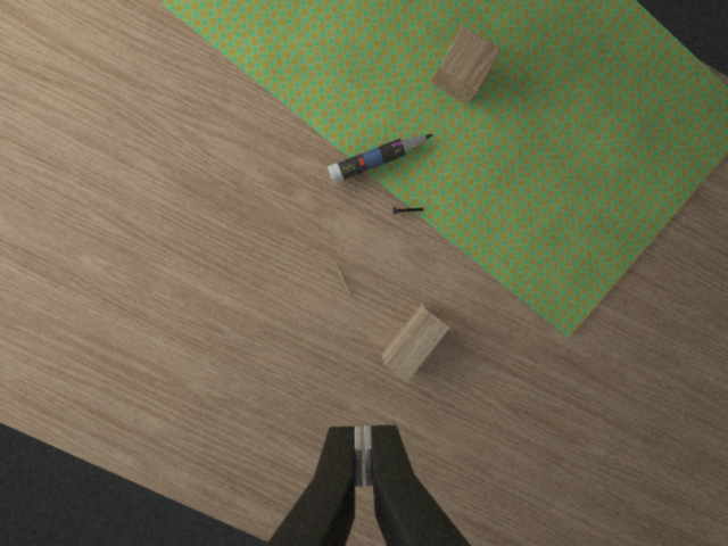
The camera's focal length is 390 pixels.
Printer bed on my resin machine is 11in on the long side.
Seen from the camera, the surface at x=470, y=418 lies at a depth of 16.5in.
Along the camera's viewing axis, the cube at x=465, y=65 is 13.4in out.
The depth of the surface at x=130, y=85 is 14.8in.
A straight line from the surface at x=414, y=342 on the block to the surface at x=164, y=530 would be 53in long.
